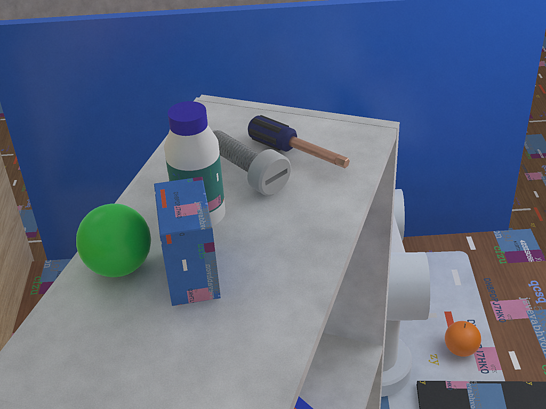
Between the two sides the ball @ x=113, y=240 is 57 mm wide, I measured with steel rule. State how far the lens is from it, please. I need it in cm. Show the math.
Physical span = 5.7 cm (from the question)
Edges: (87, 266), (139, 214)
Span in pixels = √((139 − 87)² + (266 − 214)²) = 74 px
Focal length ≈ 800 px
Depth = focal length × physical span / span in pixels = 800 × 5.7 / 74 = 61.6 cm
